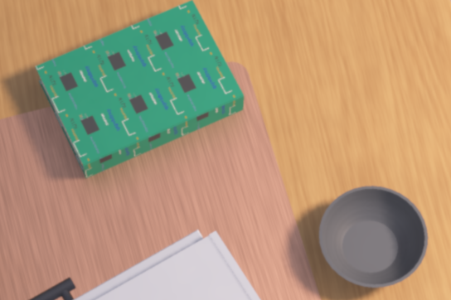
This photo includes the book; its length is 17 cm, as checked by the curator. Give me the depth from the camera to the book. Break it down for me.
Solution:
Actual span = 17.0 cm (given)
Edge pixels: (58, 123), (220, 52)
Span in pixels = √((220 - 58)² + (123 - 52)²) = 177 px
Focal length ≈ 1400 px
Distance = focal length × actual span / span in pixels = 1400 × 17.0 / 177 = 134.5 cm
